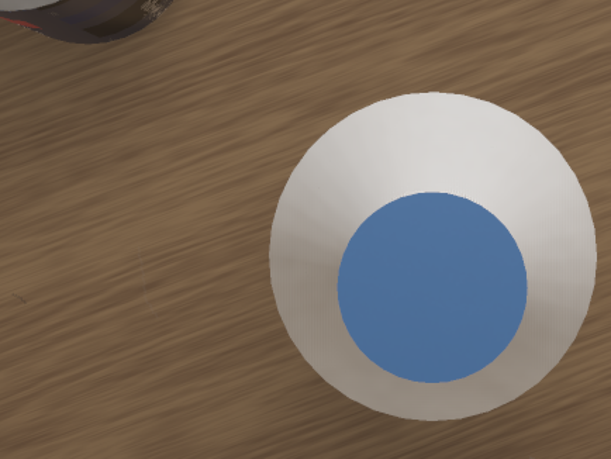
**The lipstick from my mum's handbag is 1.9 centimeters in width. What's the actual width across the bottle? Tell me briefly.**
Close to 7.5 centimeters.

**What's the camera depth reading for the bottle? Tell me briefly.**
I'd say 24.4 centimeters.

